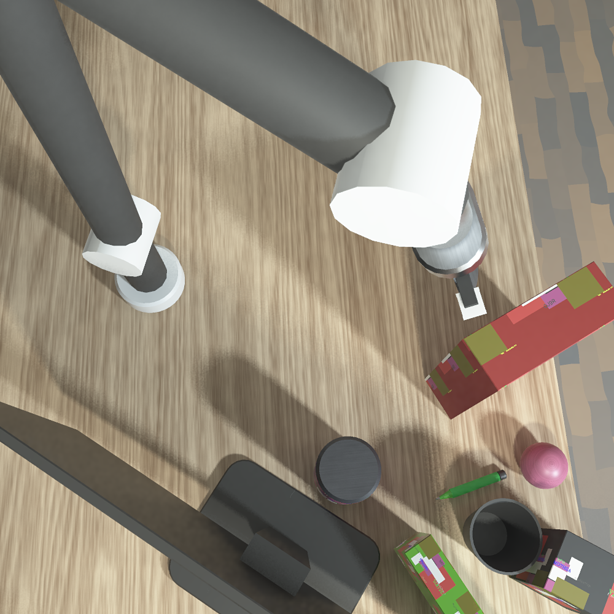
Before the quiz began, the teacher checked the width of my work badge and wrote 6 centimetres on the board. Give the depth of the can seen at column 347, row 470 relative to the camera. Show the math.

Real size ≈ 7.5 cm
Edge pixels: (314, 470), (380, 470)
Size in pixels = 380 − 314 = 66 px
Focal length ≈ 680 px
Depth = focal length × real size ÷ size in pixels = 680 × 7.5 ÷ 66 = 77.3 cm
